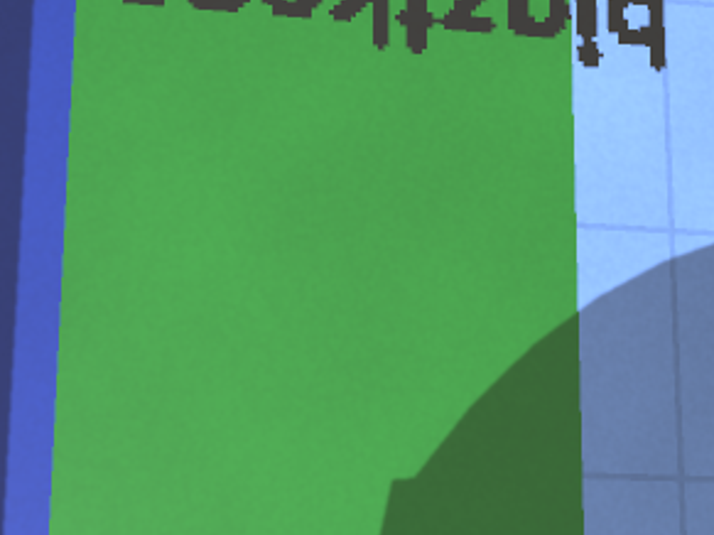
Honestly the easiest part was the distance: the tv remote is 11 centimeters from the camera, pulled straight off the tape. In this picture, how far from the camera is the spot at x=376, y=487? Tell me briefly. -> Looks like 11.4 centimeters.
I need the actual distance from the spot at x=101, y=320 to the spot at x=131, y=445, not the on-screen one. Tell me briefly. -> About 1.3 centimeters, straight-line.
